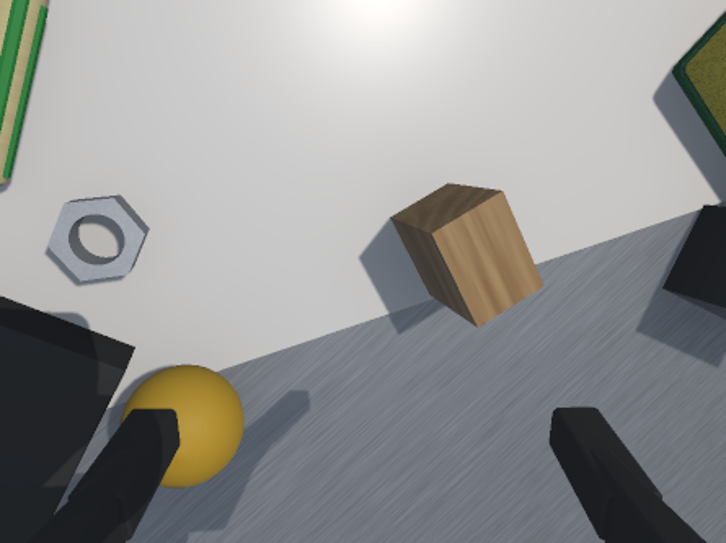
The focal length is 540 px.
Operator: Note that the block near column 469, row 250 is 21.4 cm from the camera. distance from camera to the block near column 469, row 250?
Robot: 21.4 cm
